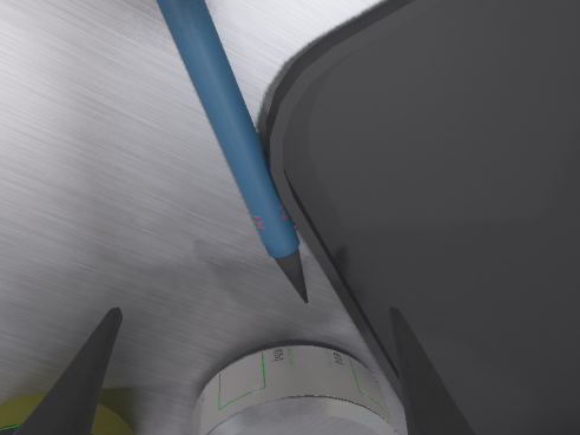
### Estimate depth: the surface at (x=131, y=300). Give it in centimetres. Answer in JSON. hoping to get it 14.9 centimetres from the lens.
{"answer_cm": 17.9}

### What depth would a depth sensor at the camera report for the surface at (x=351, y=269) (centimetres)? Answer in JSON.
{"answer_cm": 18}

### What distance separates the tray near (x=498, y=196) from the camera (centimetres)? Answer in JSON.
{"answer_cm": 17.3}

